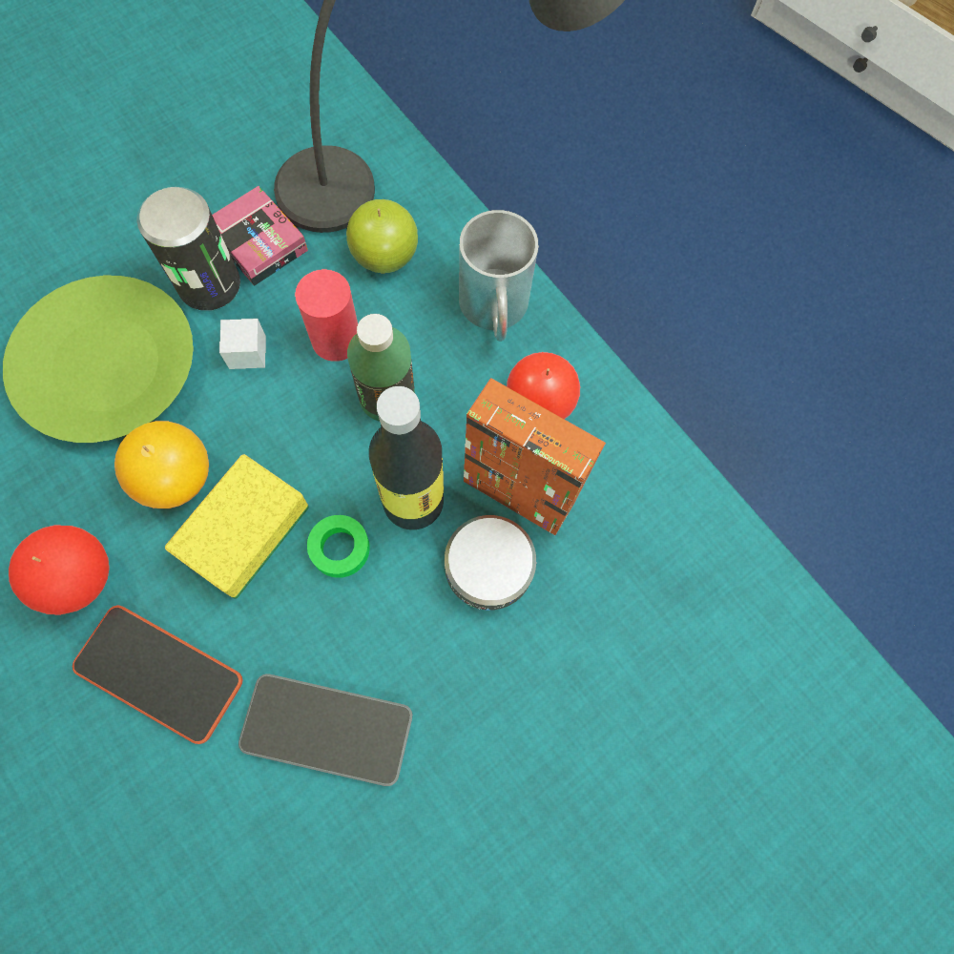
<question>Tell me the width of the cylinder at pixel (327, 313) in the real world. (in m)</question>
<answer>Around 0.048 m, I'd say.</answer>
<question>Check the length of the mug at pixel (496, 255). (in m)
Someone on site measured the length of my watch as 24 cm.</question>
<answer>Roughly 0.121 m at its longest.</answer>
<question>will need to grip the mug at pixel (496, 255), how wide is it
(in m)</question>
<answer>Around 0.071 m across.</answer>
